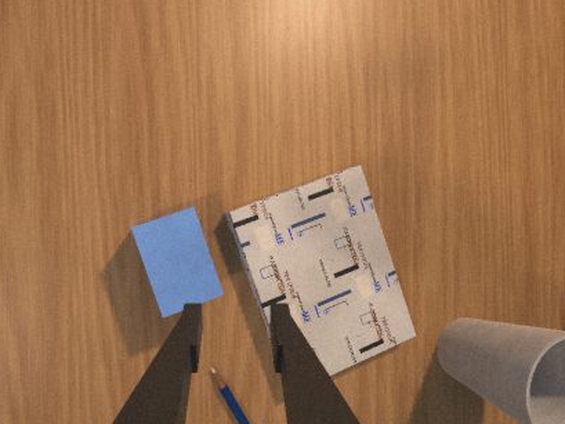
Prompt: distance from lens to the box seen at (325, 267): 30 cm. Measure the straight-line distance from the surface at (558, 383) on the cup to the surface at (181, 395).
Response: 30.8 cm

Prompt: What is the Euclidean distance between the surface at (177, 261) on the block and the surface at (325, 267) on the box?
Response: 10.6 cm

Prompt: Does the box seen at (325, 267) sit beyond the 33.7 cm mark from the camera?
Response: no

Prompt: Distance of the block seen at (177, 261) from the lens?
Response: 24.7 cm

